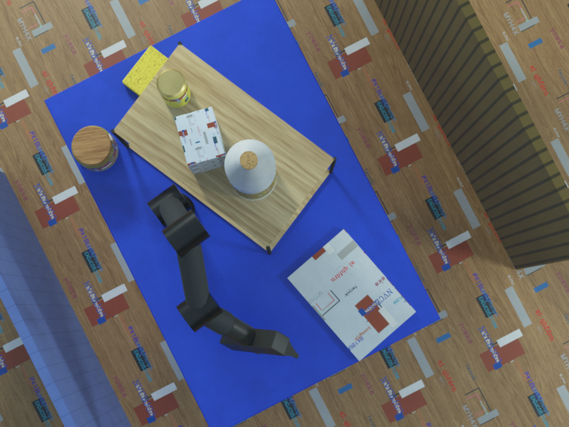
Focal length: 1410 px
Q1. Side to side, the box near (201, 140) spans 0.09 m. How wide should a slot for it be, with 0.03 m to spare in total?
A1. 0.12 m

